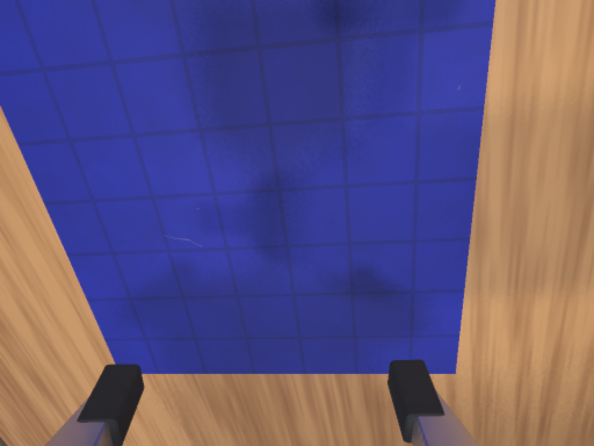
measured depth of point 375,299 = 232 millimeters
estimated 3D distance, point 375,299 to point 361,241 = 38 millimeters
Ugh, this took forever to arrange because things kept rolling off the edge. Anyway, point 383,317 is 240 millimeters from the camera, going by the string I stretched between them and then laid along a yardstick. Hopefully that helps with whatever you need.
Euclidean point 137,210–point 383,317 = 144 millimeters
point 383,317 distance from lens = 240 millimeters
